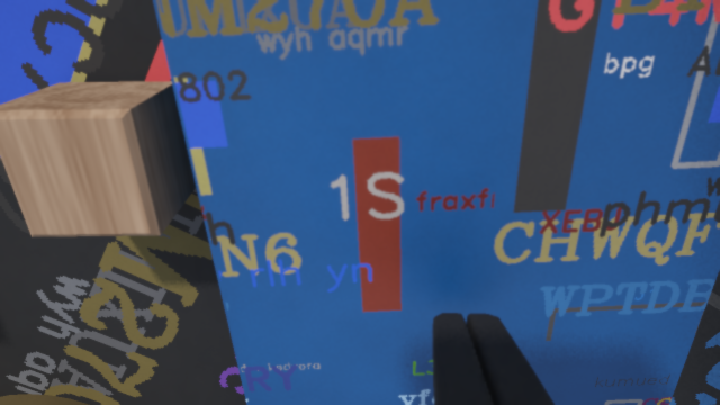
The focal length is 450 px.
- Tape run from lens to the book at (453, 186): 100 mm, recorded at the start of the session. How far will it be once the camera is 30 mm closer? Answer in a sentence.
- Going by the figure you gave, it's 70 mm.
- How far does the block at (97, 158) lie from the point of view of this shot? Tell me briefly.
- 94 mm from the camera.
